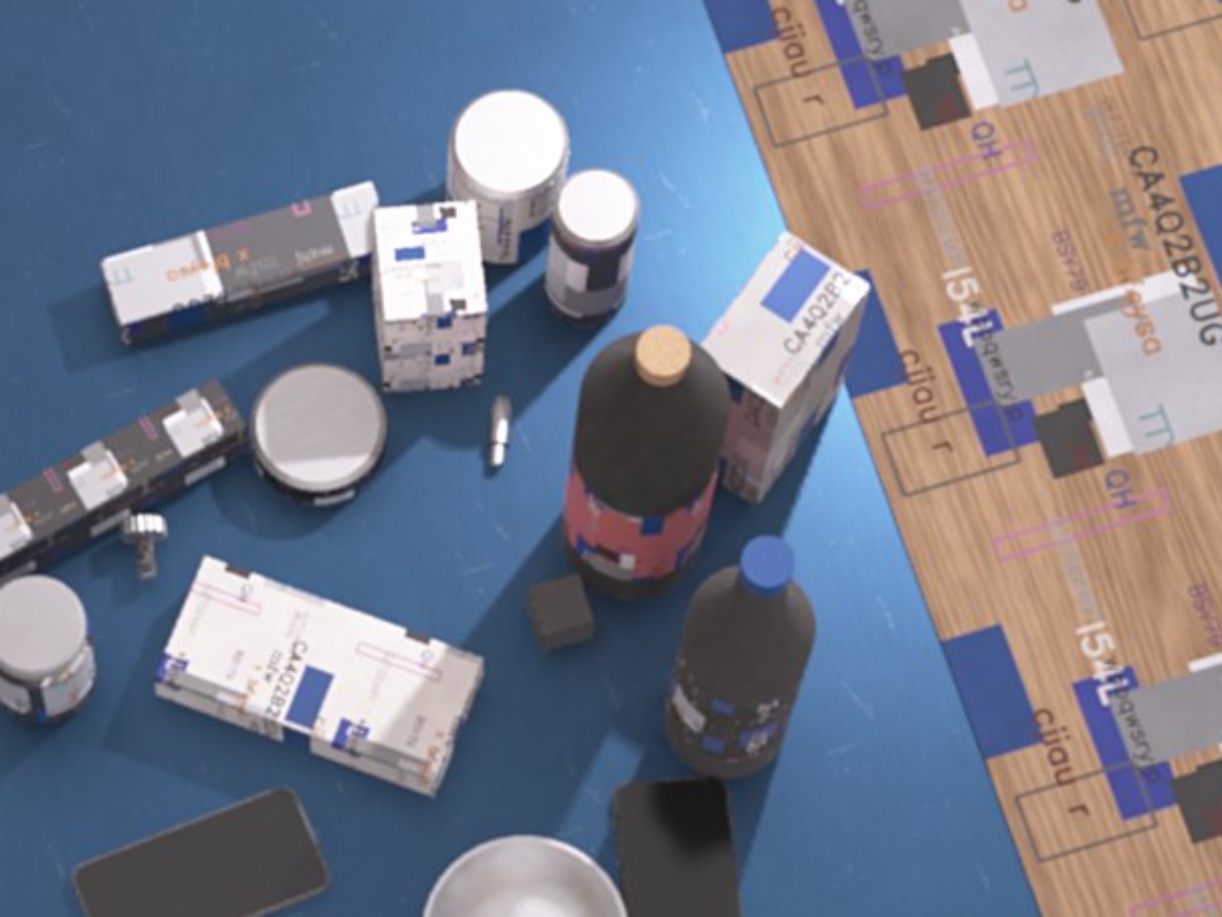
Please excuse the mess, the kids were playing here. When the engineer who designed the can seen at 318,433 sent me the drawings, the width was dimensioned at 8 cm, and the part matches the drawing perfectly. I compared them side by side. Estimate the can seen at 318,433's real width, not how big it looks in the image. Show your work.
Physical size = 8.0 cm (from the question)
No estimate is needed, so the answer is 8.0 cm.
